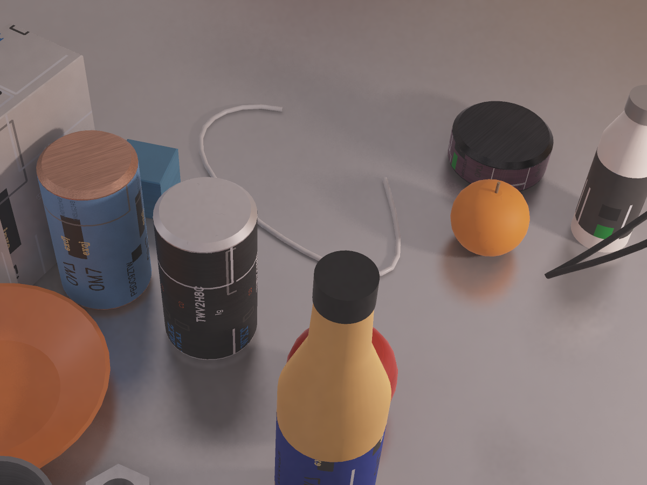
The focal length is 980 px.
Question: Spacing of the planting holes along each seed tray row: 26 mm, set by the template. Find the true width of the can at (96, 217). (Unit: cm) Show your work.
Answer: Distance from the camera: about 66.3 cm
Edge pixels: (50, 230), (144, 209)
Apparent size = sqrt((144 - 50)^2 + (230 - 209)^2) = 96 px
Real size = distance from the camera * apparent size / focal length = 66.3 * 96 / 980 = 6.5 cm
